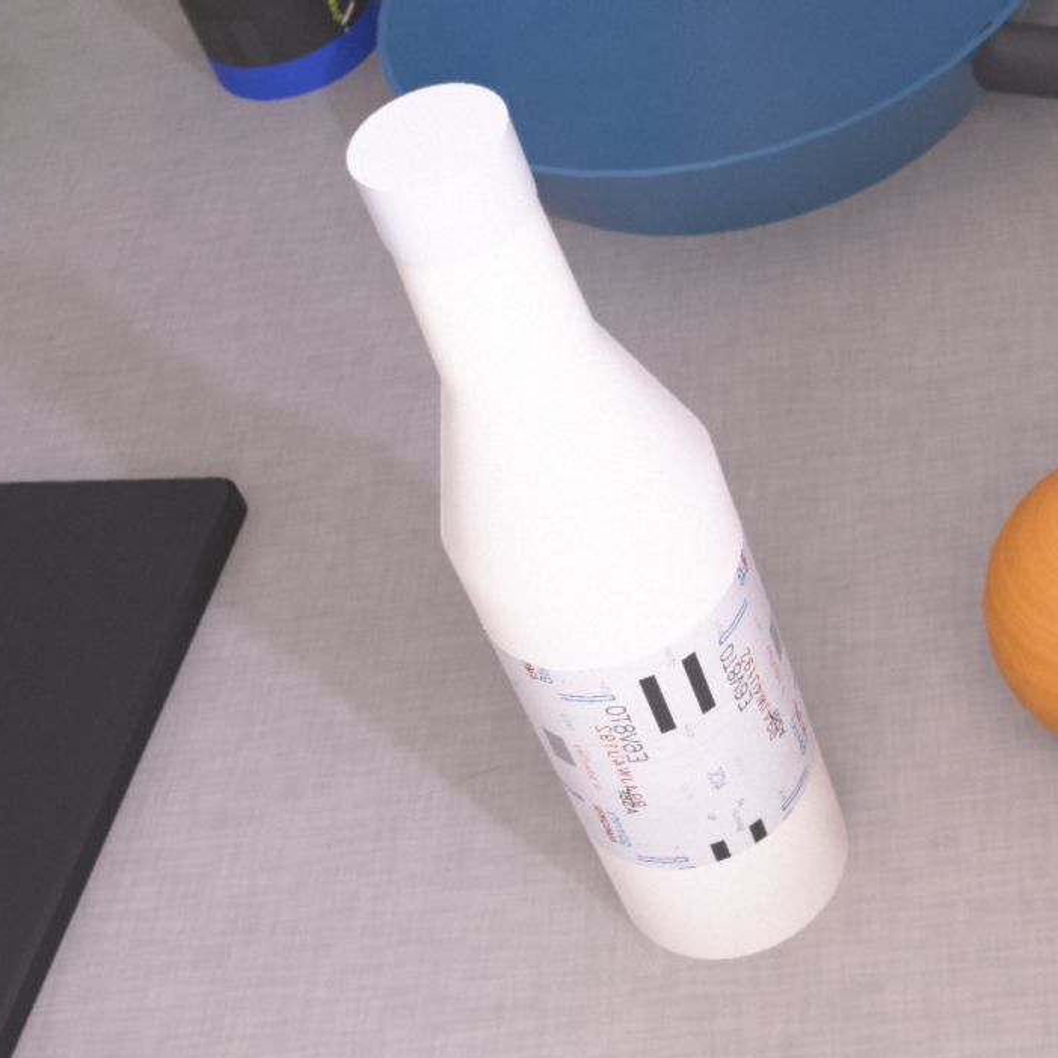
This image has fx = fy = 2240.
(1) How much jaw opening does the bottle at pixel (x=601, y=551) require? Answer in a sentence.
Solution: The bottle at pixel (x=601, y=551) has a width of 5.8 cm.
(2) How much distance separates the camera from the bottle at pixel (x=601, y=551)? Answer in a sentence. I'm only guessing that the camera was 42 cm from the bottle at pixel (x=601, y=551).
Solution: The camera is separated from the bottle at pixel (x=601, y=551) by 44.5 cm.
